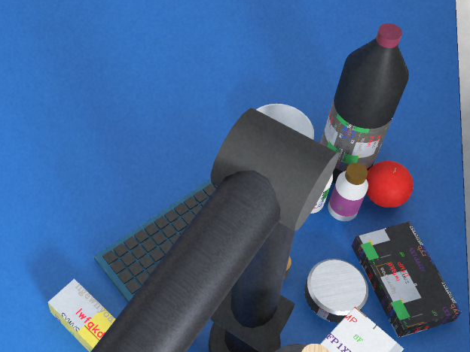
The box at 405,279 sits 42.3 inches from the camera.
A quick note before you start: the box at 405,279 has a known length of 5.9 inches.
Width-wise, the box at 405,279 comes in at 3.7 inches.
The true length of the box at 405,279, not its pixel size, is 5.9 inches.
